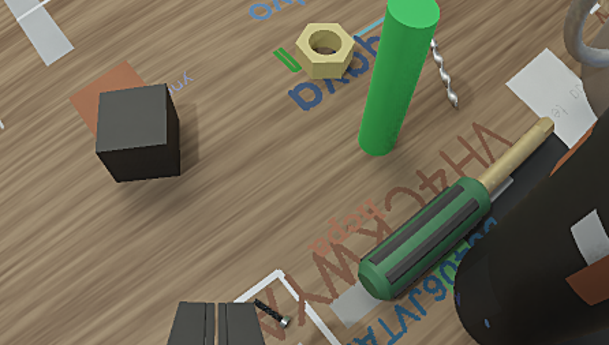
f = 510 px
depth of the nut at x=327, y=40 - 10.1 inches
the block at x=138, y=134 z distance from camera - 7.9 inches
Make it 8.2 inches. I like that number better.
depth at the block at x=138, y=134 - 7.9 inches
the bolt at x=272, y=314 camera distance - 7.8 inches
